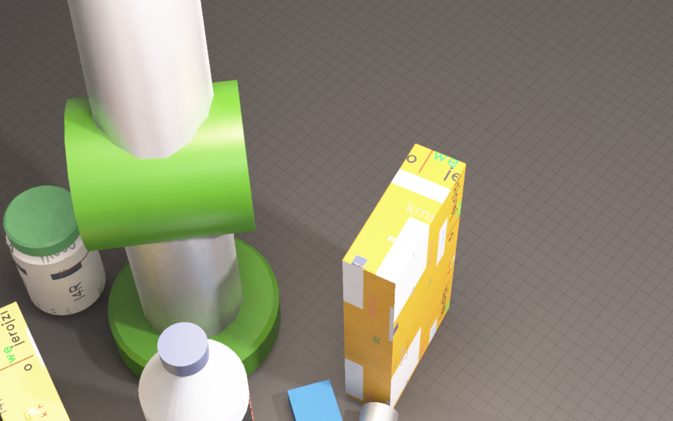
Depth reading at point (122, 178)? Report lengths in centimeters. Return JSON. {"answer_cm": 71.9}
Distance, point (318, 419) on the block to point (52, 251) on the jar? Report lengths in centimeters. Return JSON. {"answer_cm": 22.6}
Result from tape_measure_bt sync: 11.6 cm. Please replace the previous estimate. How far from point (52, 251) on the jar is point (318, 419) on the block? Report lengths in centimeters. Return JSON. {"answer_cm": 11.6}
